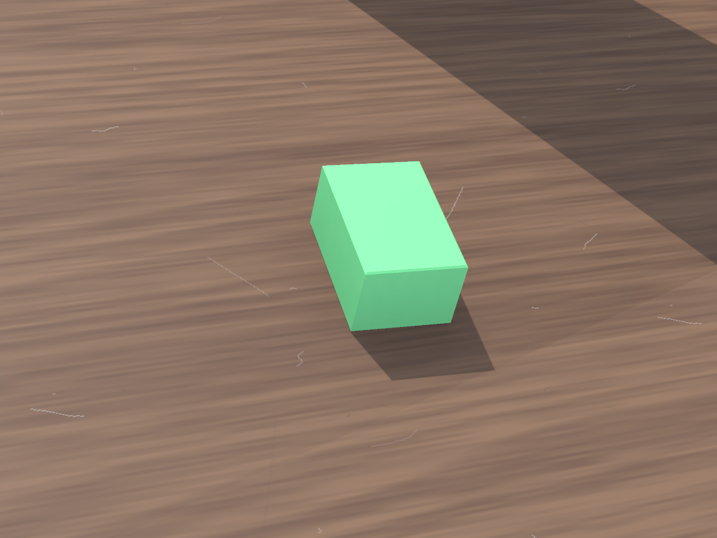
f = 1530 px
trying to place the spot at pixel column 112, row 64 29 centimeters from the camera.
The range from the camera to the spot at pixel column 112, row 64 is 50 centimeters.
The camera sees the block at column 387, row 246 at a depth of 42 centimeters.
